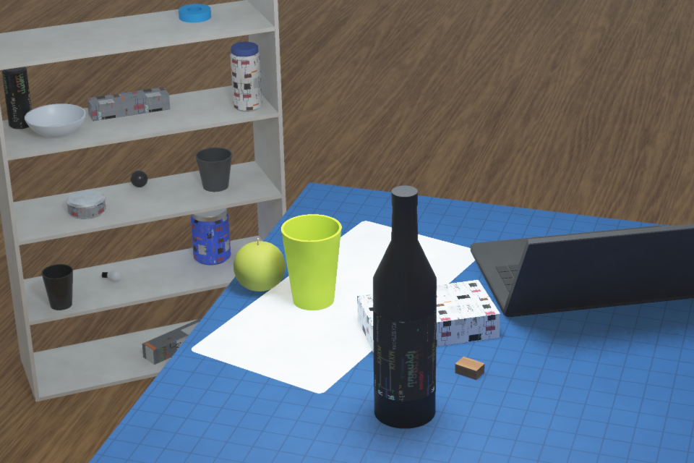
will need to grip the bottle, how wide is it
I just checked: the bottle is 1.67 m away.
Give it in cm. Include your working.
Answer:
Depth ≈ 167.0 cm (from the question)
Endpoints: (373, 307), (436, 307)
Size in pixels = 436 − 373 = 63 px
Focal length ≈ 1490 px
Actual size = depth × size in pixels ÷ focal length = 167.0 × 63 ÷ 1490 = 7.1 cm
